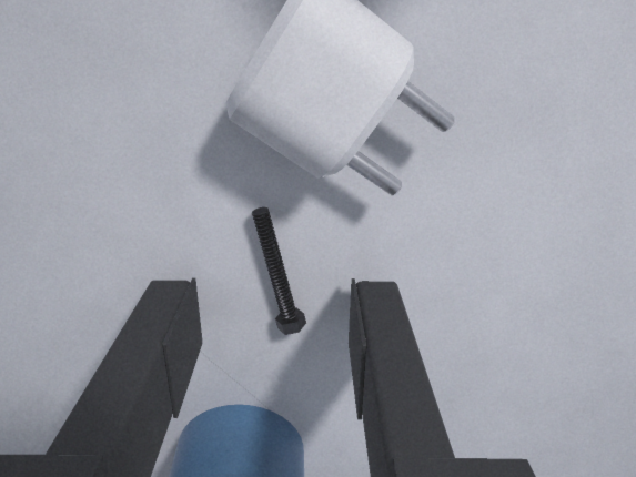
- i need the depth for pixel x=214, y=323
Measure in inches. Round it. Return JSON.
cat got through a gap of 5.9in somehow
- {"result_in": 6}
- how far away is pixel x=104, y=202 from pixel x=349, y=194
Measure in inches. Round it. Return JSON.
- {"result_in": 3}
